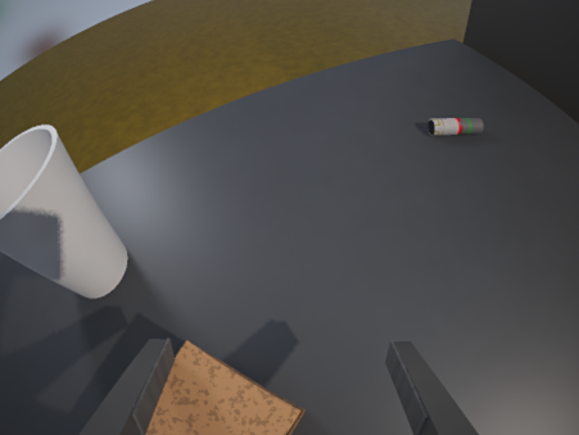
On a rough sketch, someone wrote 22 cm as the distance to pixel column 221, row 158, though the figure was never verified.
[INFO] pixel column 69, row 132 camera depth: 148 cm
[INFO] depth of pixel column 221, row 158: 24 cm
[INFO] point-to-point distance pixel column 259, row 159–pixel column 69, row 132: 182 cm
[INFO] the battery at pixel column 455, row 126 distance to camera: 23 cm
